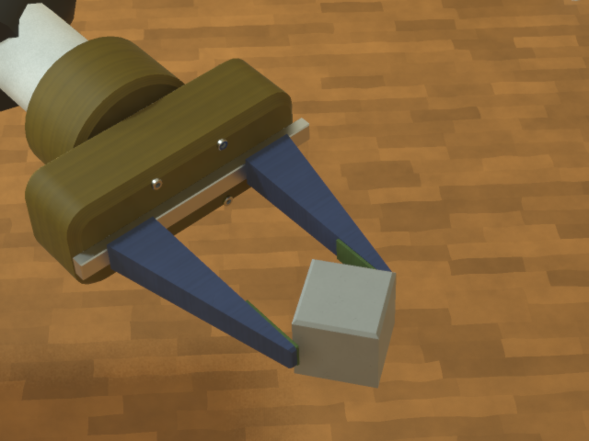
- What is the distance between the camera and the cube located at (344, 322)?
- 20.7in
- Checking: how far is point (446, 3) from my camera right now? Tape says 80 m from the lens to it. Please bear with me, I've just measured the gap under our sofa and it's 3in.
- 80 m can't be right. It looks like about 80in.
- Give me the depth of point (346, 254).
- 22.4in
